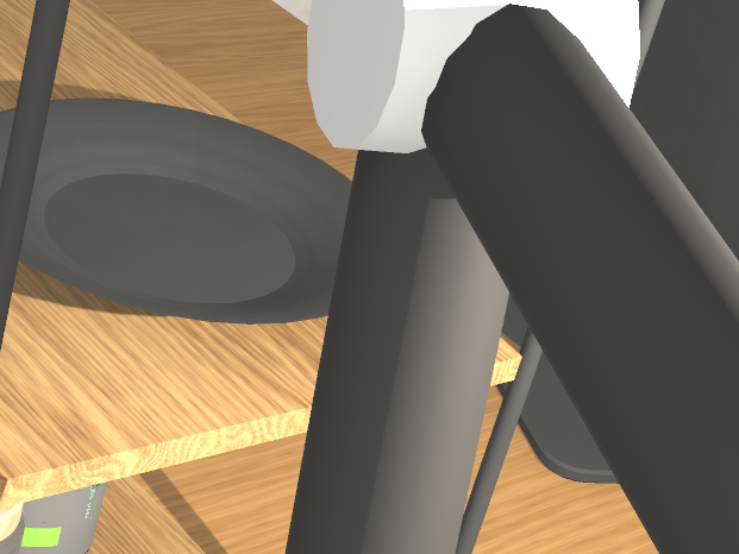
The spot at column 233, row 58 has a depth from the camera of 65 inches.
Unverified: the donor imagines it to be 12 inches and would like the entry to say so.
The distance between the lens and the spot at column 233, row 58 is 65 inches.
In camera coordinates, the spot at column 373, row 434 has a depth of 21 inches.
